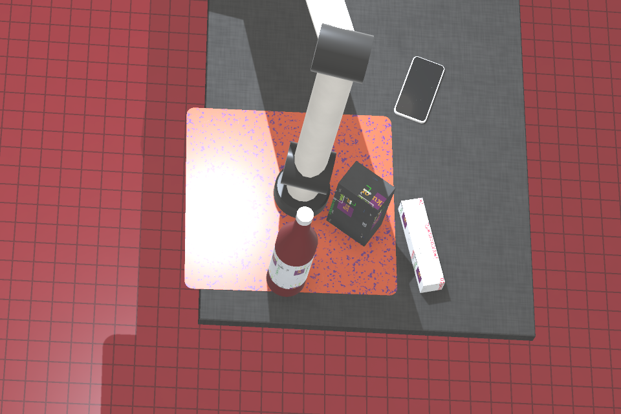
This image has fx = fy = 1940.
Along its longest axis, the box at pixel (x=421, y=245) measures 19 cm.
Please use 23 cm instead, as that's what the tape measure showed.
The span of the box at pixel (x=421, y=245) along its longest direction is 23 cm.
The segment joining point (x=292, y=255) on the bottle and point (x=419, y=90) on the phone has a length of 70 cm.
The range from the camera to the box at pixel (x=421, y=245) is 462 cm.
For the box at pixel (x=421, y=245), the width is 6 cm.
